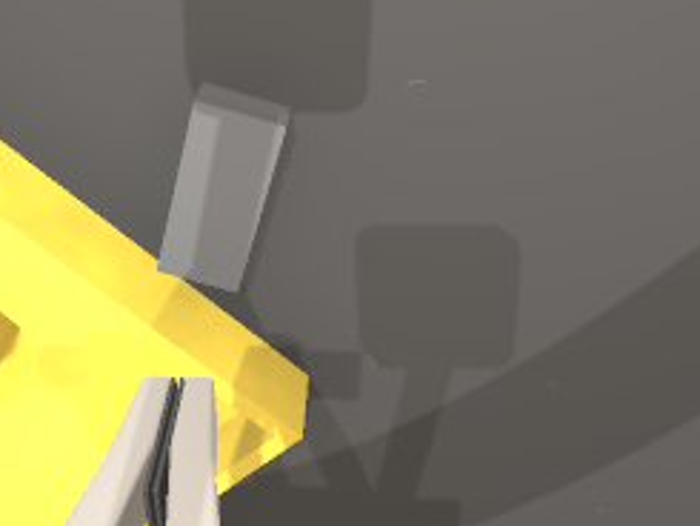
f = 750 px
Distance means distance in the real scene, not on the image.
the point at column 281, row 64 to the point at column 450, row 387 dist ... 14.1 cm
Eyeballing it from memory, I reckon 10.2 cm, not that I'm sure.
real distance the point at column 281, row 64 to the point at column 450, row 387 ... 14.1 cm
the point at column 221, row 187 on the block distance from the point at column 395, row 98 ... 5.9 cm
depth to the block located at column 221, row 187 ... 22.7 cm
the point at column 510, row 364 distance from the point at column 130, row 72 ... 16.9 cm
